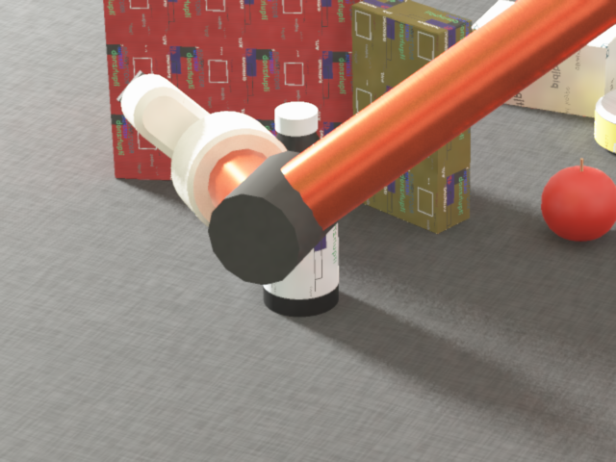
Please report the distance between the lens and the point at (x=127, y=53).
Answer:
approx. 1.8m
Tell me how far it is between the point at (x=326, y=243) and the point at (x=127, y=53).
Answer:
approx. 0.3m
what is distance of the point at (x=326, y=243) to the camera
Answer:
approx. 1.6m
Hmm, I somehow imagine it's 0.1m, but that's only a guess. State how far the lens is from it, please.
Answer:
approx. 1.6m
